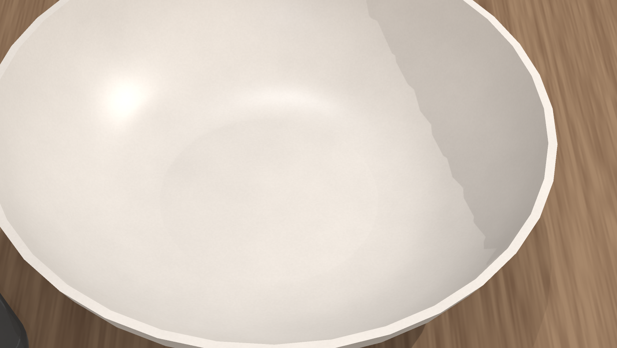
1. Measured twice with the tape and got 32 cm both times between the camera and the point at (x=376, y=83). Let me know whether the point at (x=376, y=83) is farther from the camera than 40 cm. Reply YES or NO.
NO
